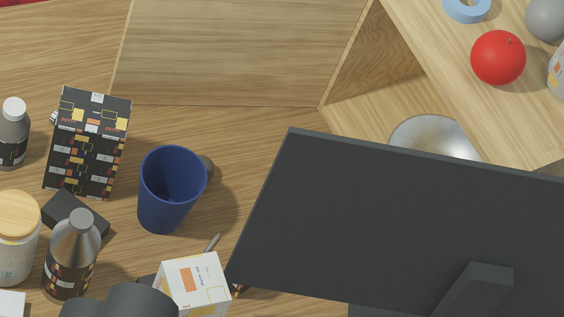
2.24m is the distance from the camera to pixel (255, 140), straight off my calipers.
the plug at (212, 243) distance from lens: 2.13m
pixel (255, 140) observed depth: 2.24m
